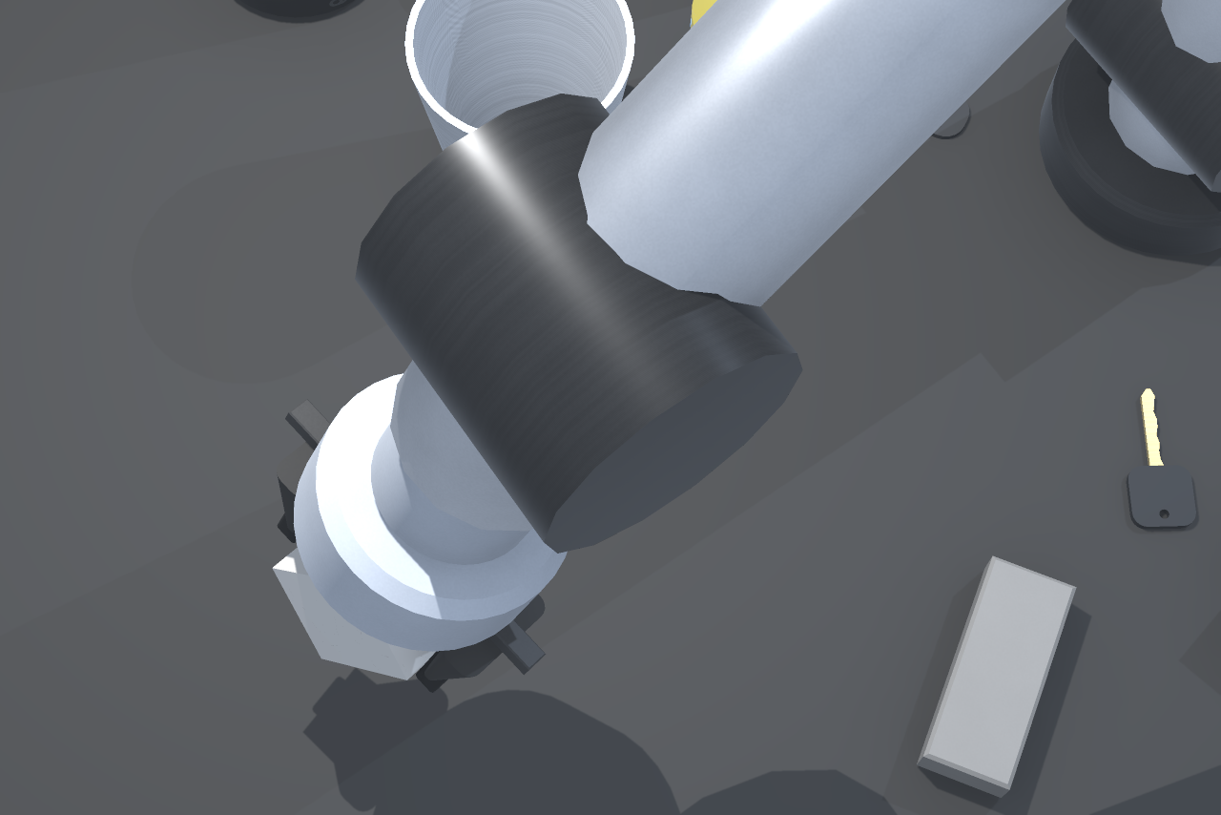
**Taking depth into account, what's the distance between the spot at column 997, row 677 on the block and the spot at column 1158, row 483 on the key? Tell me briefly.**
11.3 centimeters

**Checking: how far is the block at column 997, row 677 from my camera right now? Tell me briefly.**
Depth: 80 centimeters.

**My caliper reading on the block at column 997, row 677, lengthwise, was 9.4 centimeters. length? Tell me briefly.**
9.4 centimeters end to end.

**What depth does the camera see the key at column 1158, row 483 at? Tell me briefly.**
The depth is 91.3 centimeters.

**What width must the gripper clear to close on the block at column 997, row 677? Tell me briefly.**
3.8 centimeters

